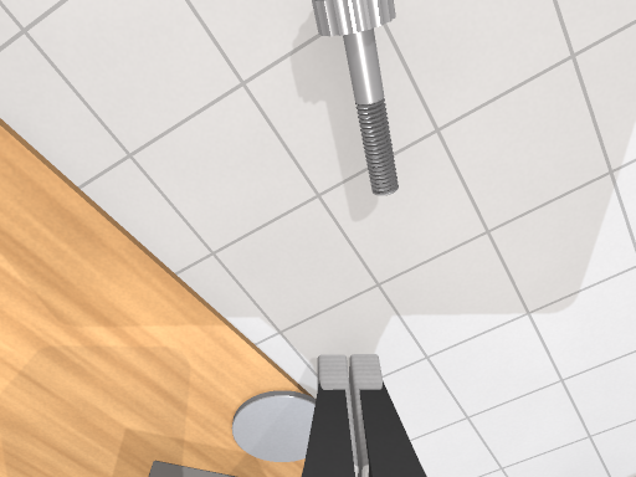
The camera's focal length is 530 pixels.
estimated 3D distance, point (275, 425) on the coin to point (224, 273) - 2 in
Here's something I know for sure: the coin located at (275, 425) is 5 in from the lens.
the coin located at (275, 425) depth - 5 in
